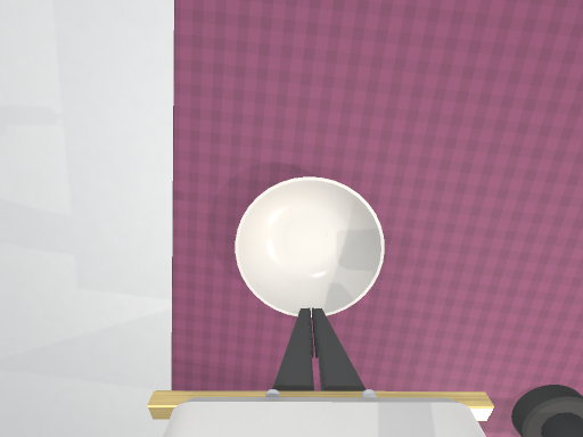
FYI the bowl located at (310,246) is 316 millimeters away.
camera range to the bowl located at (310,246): 316 millimeters
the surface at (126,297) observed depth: 1361 millimeters
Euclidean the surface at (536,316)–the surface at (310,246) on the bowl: 301 millimeters
